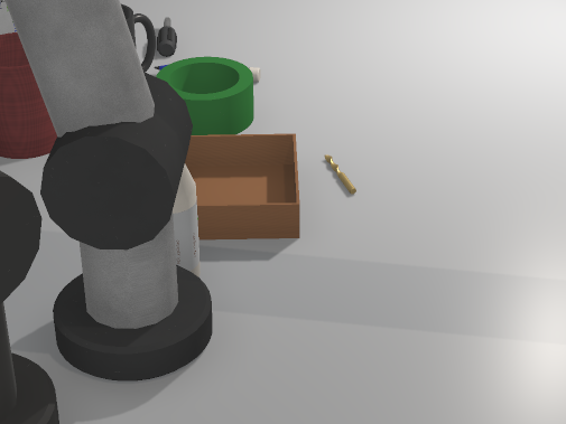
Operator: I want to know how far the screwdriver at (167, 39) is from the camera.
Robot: It's about 1542 millimeters away.
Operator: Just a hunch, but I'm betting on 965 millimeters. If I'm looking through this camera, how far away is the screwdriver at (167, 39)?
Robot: Looks like 1542 millimeters.
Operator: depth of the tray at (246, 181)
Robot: Estimated at 1300 millimeters.
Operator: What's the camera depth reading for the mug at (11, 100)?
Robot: Looks like 1312 millimeters.
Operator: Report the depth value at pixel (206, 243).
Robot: Depth: 1213 millimeters.
